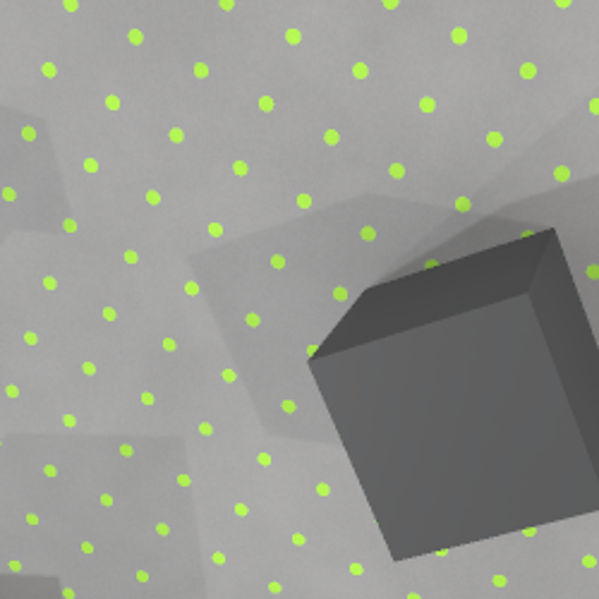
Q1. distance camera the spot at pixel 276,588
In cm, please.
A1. 31 cm

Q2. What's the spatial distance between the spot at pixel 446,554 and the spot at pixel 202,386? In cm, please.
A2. 7 cm

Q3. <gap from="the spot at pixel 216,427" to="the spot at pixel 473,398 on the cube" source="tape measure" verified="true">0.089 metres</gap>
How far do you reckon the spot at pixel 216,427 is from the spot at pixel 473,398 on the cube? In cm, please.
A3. 8.9 cm

